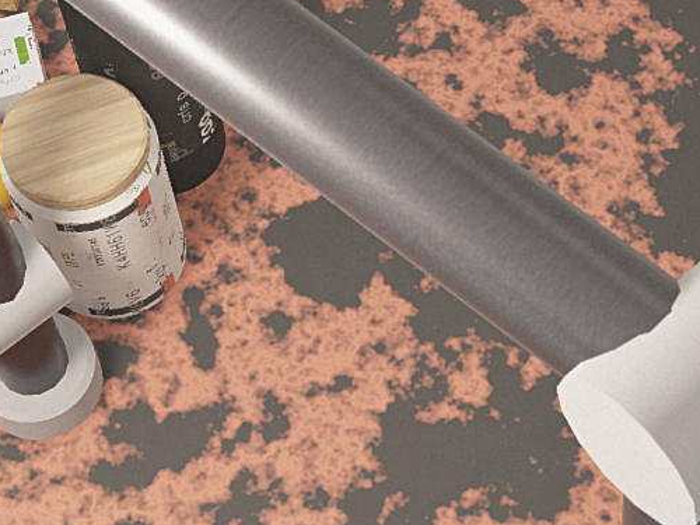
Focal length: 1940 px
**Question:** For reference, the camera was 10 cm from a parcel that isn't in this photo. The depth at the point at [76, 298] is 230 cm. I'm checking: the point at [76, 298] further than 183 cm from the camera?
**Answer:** yes

